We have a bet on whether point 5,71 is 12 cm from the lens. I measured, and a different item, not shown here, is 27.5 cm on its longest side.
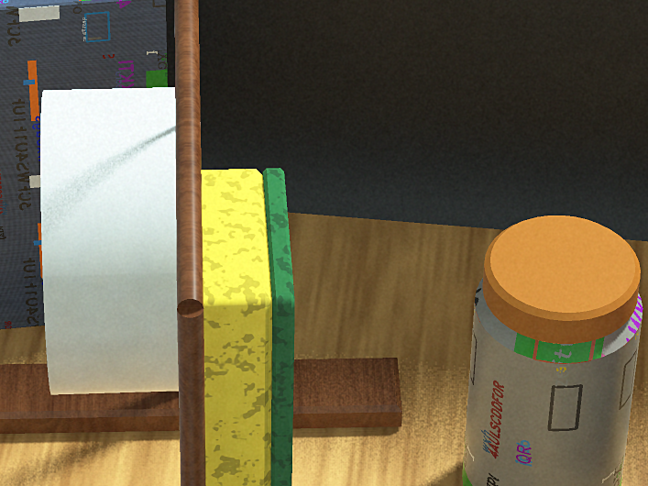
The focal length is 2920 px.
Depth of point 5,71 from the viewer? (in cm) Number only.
108
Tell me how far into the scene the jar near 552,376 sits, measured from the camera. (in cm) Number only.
102.4
